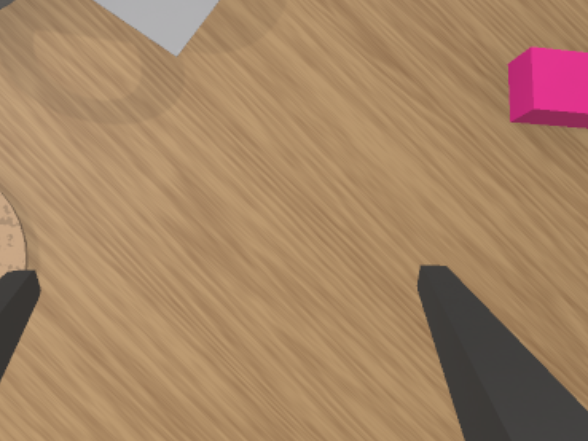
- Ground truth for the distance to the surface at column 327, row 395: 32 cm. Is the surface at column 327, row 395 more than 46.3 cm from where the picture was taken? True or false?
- False
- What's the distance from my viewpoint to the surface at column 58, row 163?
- Around 30.9 cm
